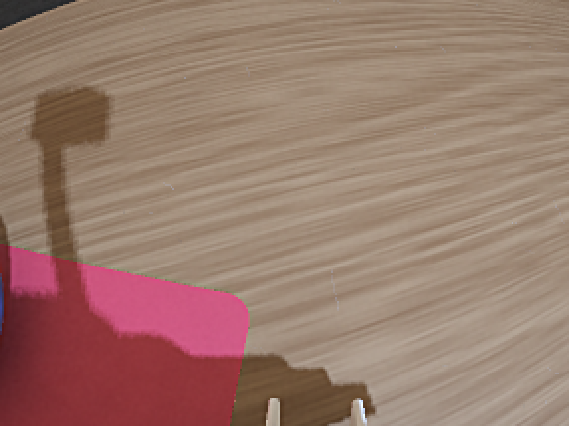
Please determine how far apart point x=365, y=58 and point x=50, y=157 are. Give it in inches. Point x=365, y=58 and point x=50, y=157 are 9 inches apart.
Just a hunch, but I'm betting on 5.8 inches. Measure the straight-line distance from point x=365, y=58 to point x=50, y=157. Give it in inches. Straight-line distance, point x=365, y=58 to point x=50, y=157: 9 inches.
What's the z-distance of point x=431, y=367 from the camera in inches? The camera is separated from point x=431, y=367 by 6.4 inches.
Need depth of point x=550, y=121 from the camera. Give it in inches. Point x=550, y=121 is at a depth of 10.1 inches.
